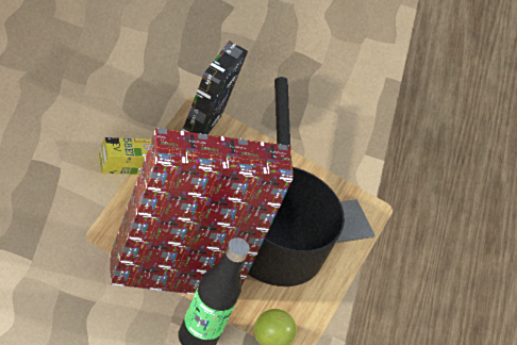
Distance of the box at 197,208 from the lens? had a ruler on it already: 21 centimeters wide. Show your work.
Real size ≈ 21.0 cm (from the question)
Opposite edges: (128, 205), (270, 224)
Size in pixels = √((270 − 128)² + (224 − 205)²) = 143 px
Focal length ≈ 1710 px
Distance from the camera = focal length × real size / size in pixels = 1710 × 21.0 / 143 = 251.1 cm
